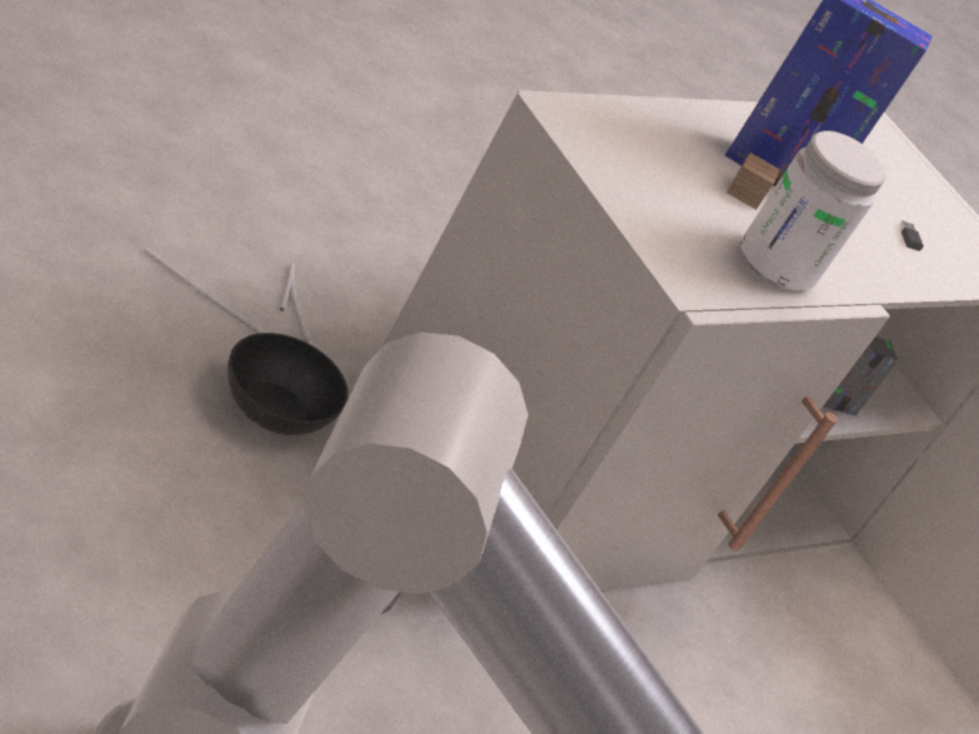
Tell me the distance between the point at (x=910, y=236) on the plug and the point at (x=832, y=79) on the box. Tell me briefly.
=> 0.6 feet or so.
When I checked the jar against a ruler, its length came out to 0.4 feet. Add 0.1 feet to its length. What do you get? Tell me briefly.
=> That would be 0.5 feet.
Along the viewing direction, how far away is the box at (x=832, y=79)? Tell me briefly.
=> 4.8 feet.
